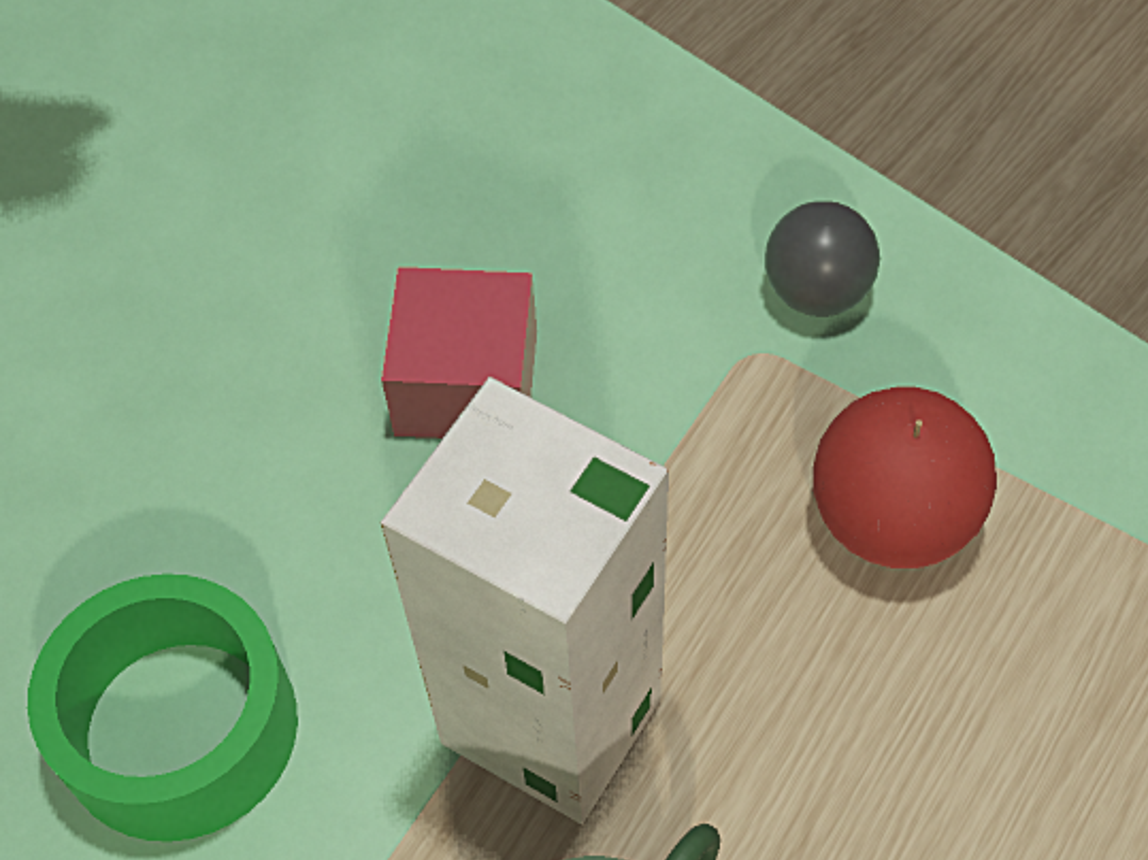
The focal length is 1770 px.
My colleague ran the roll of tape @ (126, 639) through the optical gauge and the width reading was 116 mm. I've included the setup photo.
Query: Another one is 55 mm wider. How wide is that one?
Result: 171 mm
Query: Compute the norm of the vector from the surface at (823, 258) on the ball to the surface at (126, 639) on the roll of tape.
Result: 423 mm
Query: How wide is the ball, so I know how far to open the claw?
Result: 63 mm
